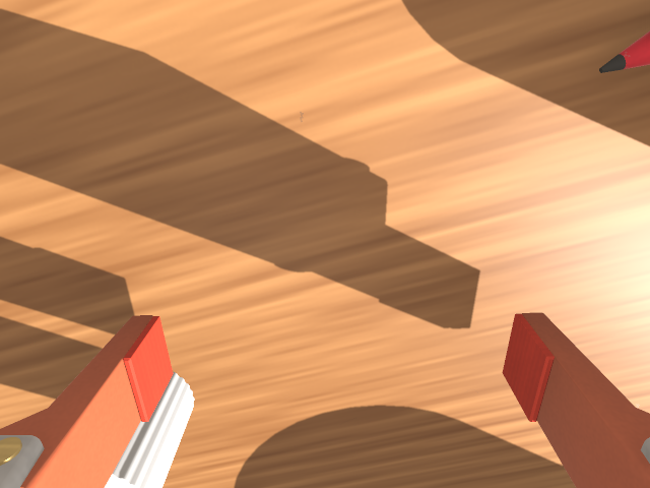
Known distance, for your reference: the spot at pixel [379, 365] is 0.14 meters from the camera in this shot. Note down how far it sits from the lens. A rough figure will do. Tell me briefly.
The stated value is 0.14 meters.

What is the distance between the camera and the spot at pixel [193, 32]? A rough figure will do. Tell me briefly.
That's 0.1 meters.

